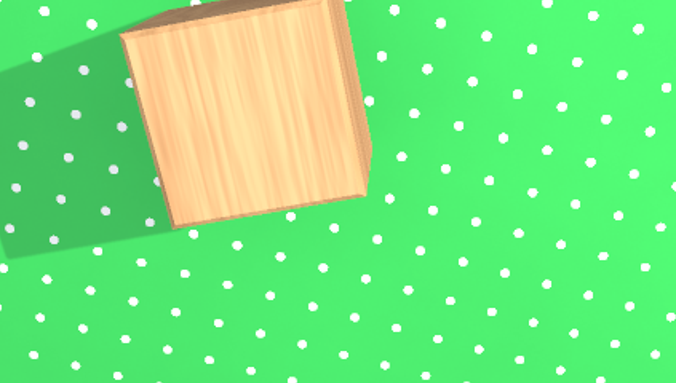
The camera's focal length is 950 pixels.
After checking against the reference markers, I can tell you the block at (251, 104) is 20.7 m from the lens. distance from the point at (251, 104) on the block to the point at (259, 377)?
10.2 centimeters
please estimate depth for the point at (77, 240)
26.9 centimeters
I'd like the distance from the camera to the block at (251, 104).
I think there's been a mix-up: it looks like 20.7 centimeters, not 20.7 m.
